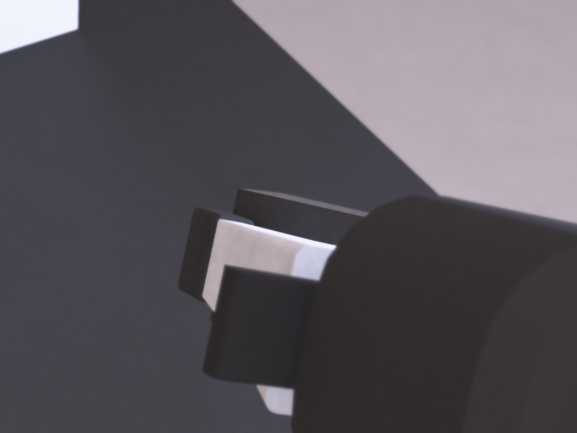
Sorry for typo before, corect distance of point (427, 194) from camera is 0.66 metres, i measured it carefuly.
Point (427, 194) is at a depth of 0.66 metres.
